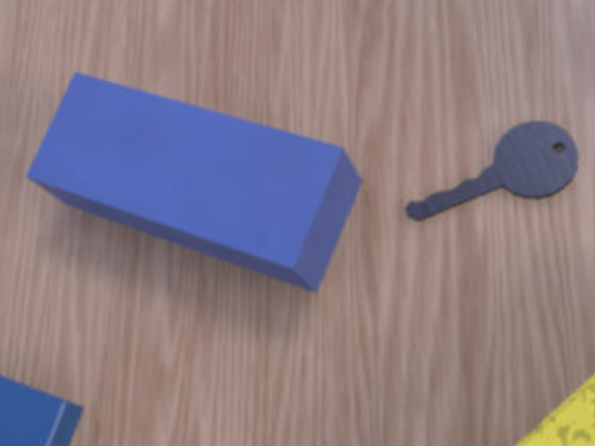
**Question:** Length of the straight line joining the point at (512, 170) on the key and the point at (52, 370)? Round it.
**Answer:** 18 cm

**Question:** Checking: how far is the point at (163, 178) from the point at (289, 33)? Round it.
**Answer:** 8 cm

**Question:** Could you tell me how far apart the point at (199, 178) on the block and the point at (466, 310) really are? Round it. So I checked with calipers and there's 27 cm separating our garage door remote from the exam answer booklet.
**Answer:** 10 cm

